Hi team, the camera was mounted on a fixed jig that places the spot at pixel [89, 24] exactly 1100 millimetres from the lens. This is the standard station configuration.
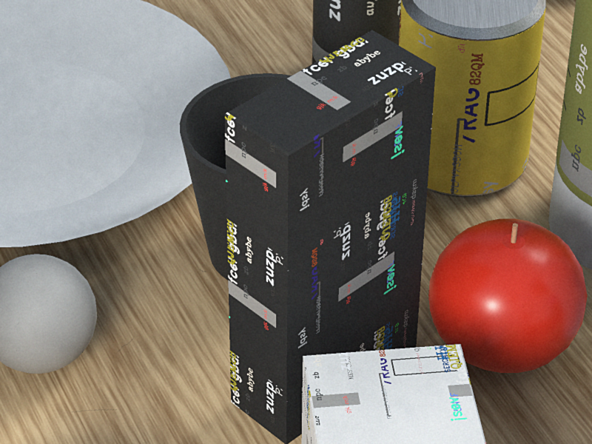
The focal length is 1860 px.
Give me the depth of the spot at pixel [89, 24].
1100 millimetres.
